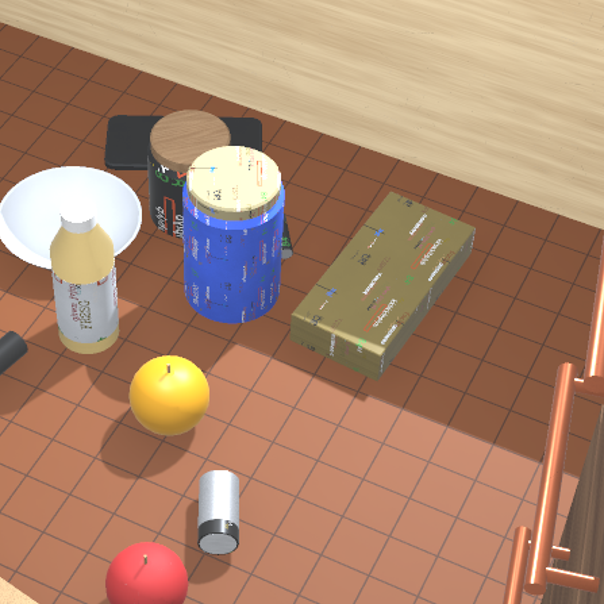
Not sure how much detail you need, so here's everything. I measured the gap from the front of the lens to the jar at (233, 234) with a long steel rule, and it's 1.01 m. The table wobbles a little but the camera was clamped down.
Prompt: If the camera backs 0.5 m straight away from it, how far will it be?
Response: 1.51 m

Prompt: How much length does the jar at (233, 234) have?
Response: 0.12 m

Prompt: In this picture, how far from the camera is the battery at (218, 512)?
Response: 0.95 m

